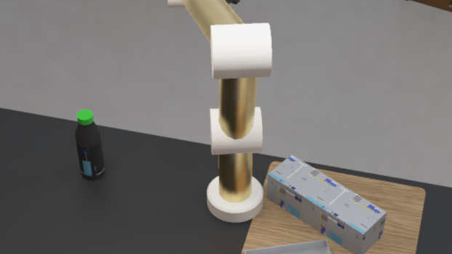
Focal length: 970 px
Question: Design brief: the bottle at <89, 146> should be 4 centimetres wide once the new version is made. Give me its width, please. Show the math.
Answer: Distance from the camera ≈ 187.0 cm
Endpoints: (77, 146), (101, 143)
Apparent size = √((101 − 77)² + (146 − 143)²) = 24 px
Actual size = distance from the camera × apparent size ÷ focal length = 187.0 × 24 ÷ 970 = 4.6 cm
